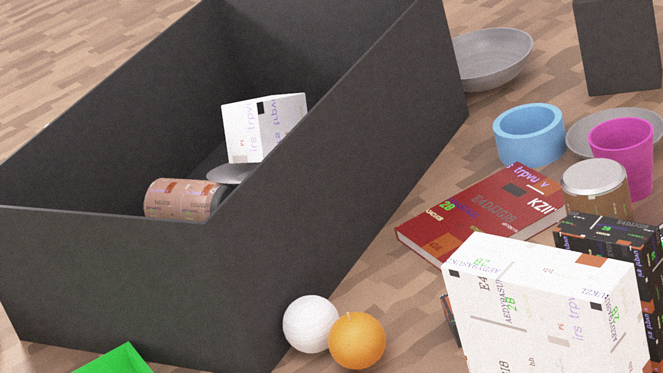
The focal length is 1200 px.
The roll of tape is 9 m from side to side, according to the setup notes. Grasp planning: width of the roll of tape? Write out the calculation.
9 m can't be right, so I'll go by the picture.
Distance from the camera ≈ 161.4 cm
Edges: (496, 143), (564, 128)
Size in pixels = √((564 − 496)² + (143 − 128)²) = 70 px
Real size = distance from the camera × size in pixels ÷ focal length = 161.4 × 70 ÷ 1200 = 9.4 cm
